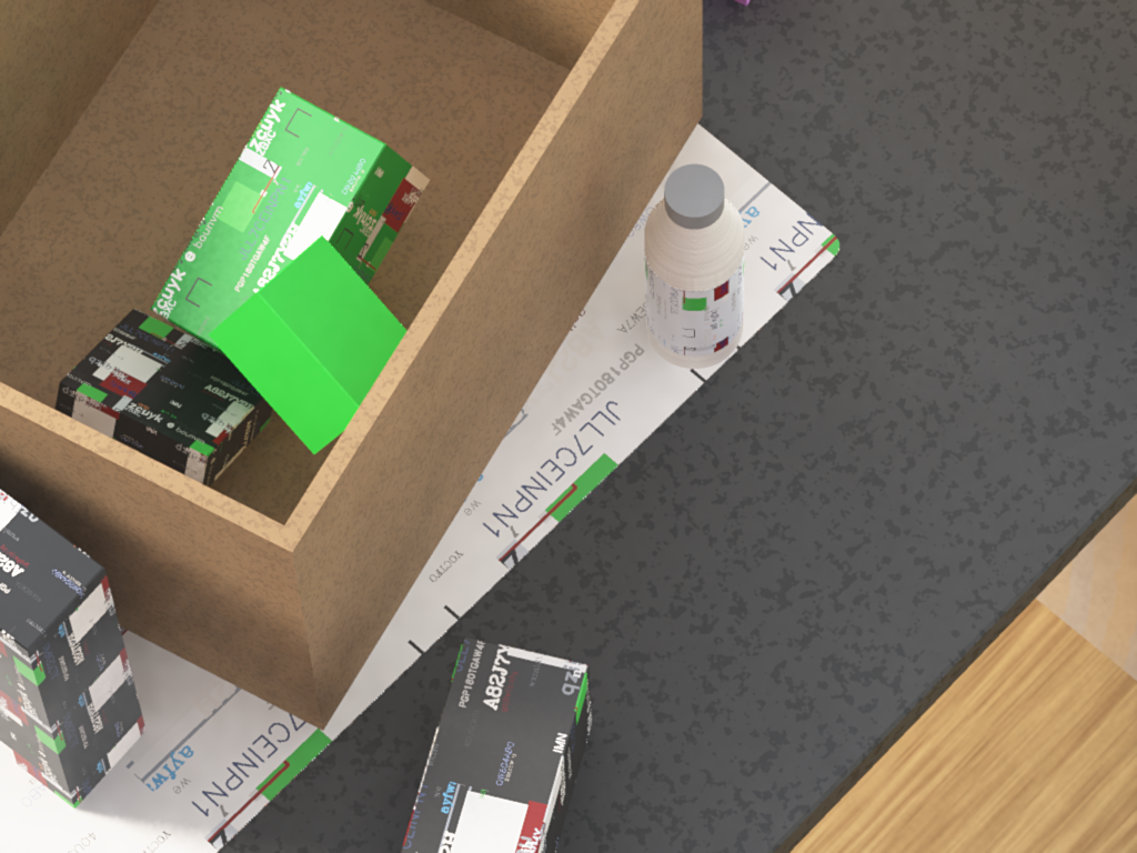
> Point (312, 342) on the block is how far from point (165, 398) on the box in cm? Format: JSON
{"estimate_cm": 14}
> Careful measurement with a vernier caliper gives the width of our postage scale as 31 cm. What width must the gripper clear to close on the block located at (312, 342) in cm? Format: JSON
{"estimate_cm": 8}
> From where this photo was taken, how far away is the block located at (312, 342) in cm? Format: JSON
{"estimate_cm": 252}
